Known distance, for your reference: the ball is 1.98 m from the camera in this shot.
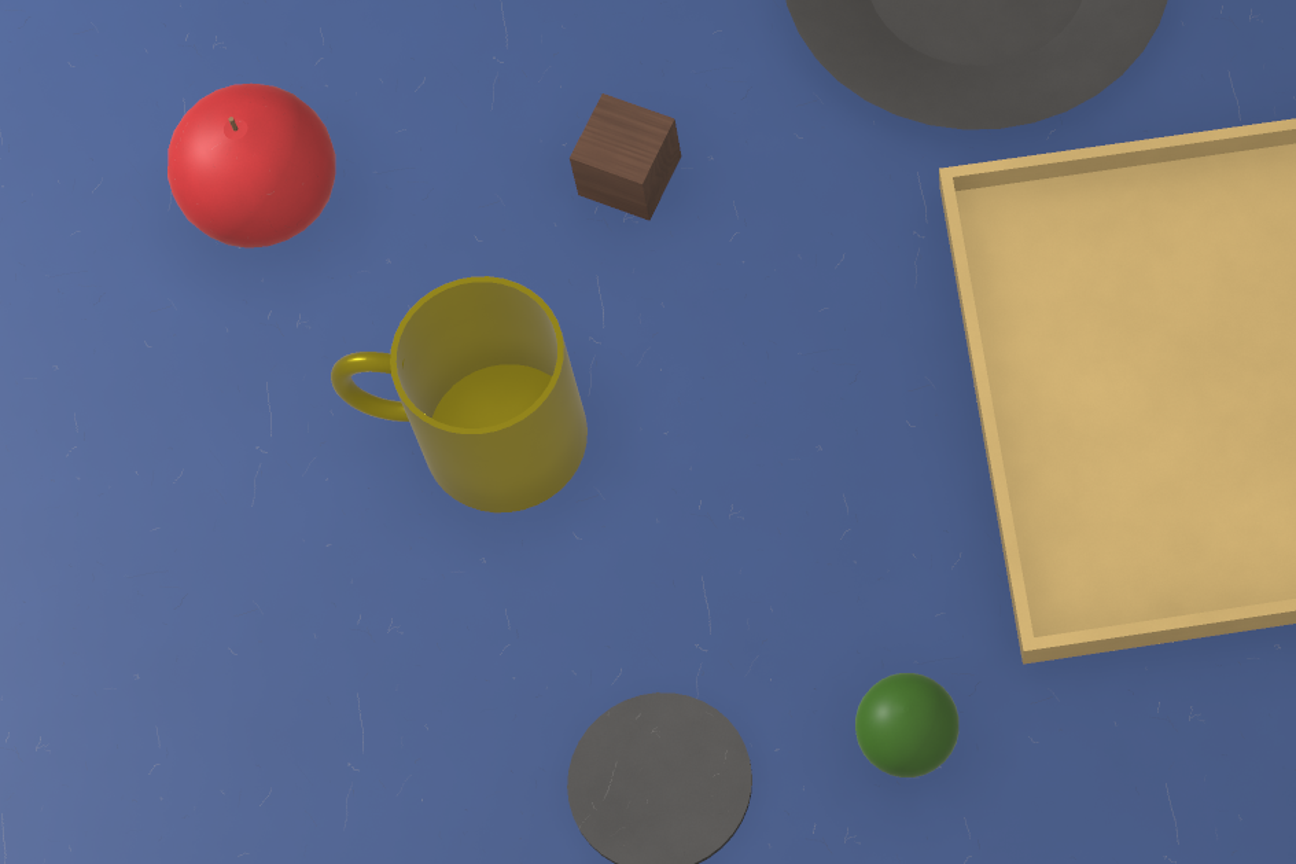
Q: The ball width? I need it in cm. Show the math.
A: Depth = 198.0 cm (your figure)
Edges: (855, 725), (957, 725)
Apparent span = 957 - 855 = 102 px
Focal length ~ 3050 px
Physical span = depth * apparent span / focal length = 198.0 * 102 / 3050 = 6.6 cm
